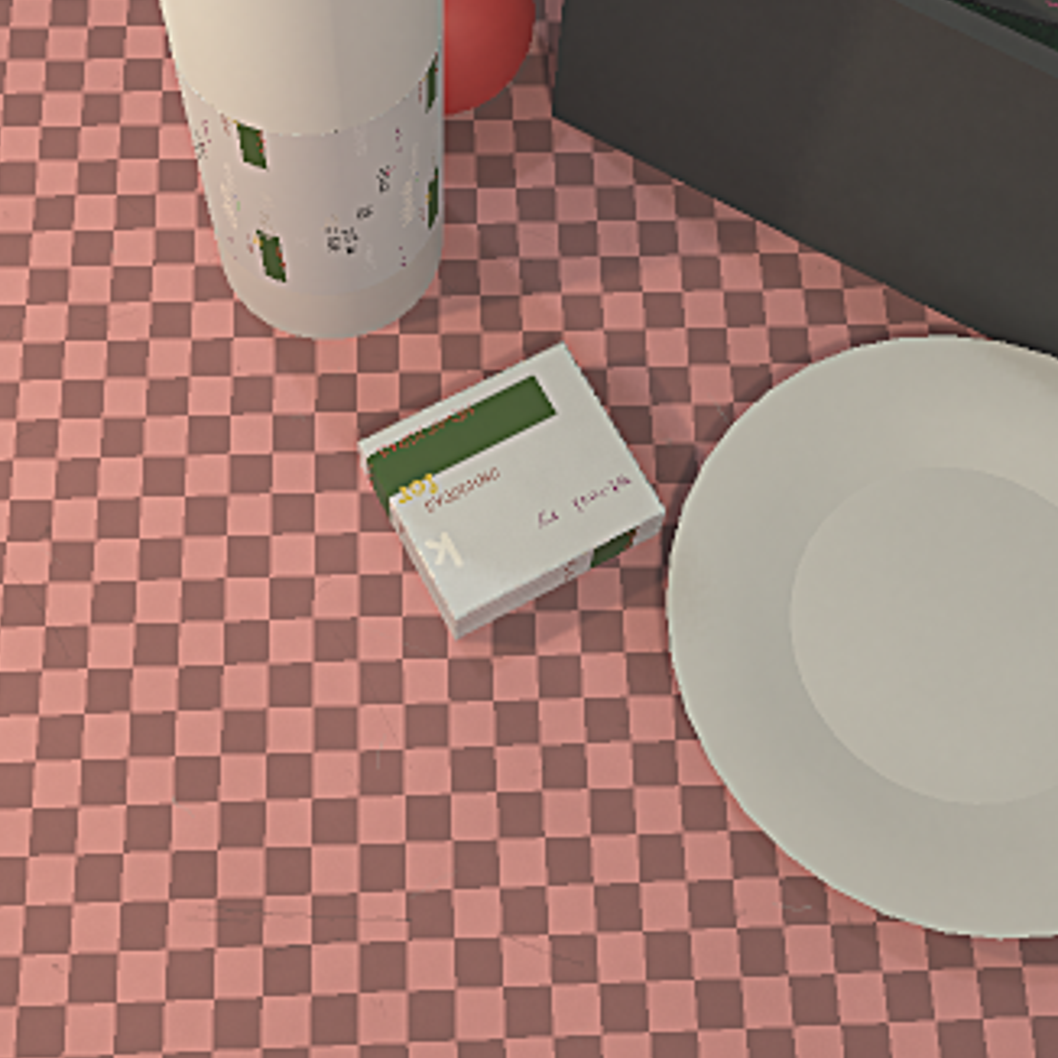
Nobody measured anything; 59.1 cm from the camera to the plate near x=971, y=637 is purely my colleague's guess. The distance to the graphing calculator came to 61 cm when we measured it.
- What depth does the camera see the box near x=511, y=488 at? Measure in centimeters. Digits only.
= 67.5
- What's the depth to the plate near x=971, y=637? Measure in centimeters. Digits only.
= 68.2
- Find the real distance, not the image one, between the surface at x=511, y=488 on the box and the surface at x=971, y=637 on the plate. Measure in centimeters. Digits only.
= 17.5
